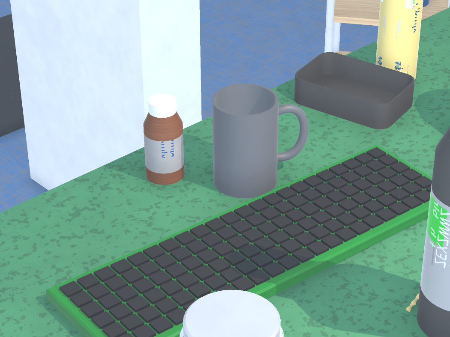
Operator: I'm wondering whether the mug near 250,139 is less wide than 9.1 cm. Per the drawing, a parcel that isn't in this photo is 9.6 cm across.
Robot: no
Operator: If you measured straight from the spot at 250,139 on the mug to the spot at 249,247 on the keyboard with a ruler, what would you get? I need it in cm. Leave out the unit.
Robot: 12.6
